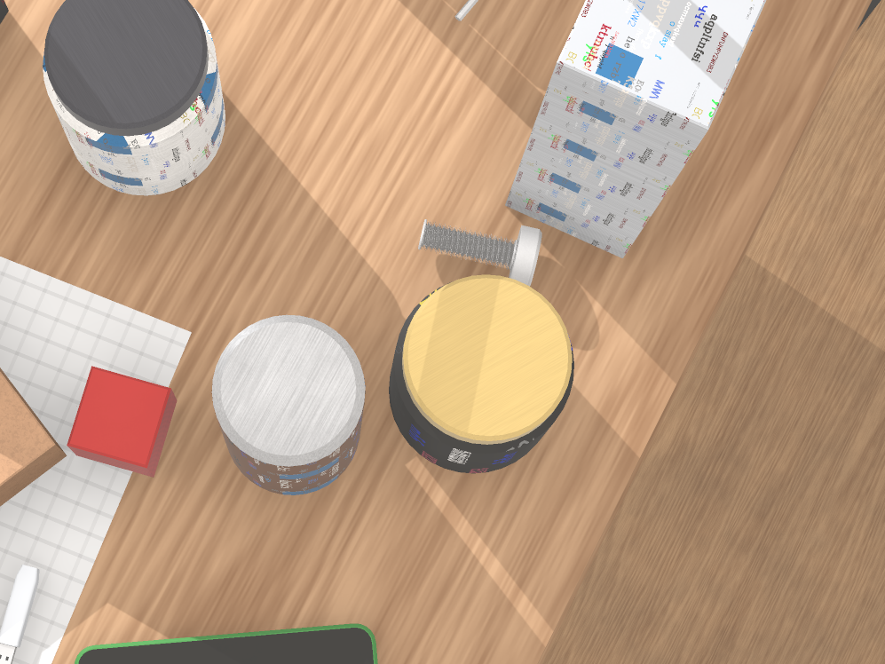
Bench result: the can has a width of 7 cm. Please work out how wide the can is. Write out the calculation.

Physical size = 7.0 cm (your figure)
Answer: 7.0 cm
